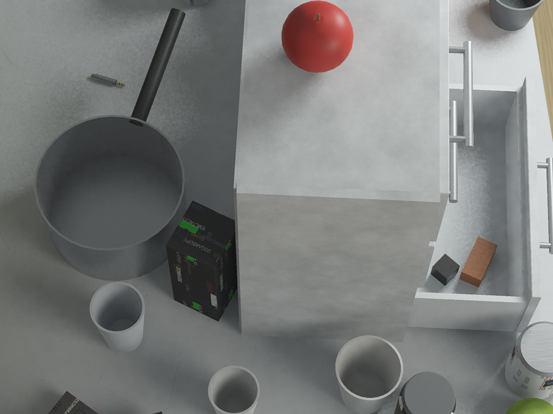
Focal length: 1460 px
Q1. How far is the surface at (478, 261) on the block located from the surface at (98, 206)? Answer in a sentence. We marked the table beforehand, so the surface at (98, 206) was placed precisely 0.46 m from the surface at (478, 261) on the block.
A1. Between the surface at (478, 261) on the block and the surface at (98, 206), the distance is 0.46 m.

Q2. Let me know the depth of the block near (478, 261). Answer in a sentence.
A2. The scene depth at the block near (478, 261) is 1.7 m.

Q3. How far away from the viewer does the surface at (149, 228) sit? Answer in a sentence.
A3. In camera coordinates, the surface at (149, 228) has a depth of 1.75 m.

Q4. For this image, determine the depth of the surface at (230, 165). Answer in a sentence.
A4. The surface at (230, 165) sits 1.79 m from the camera.

